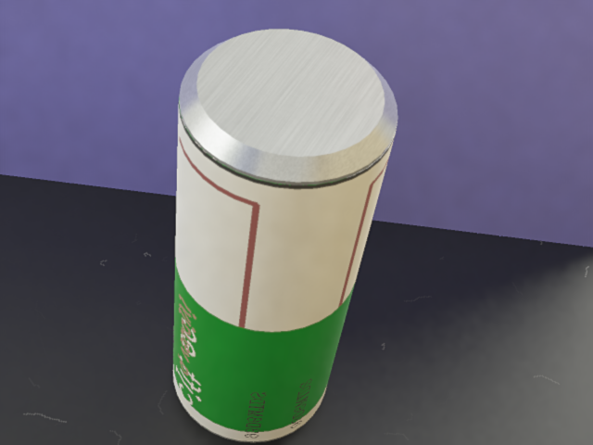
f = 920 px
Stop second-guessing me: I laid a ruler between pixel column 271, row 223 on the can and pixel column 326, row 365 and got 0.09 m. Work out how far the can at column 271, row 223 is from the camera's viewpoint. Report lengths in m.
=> 0.231 m
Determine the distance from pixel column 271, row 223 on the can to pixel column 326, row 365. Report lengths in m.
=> 0.09 m
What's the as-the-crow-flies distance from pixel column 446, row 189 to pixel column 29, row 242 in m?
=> 0.173 m
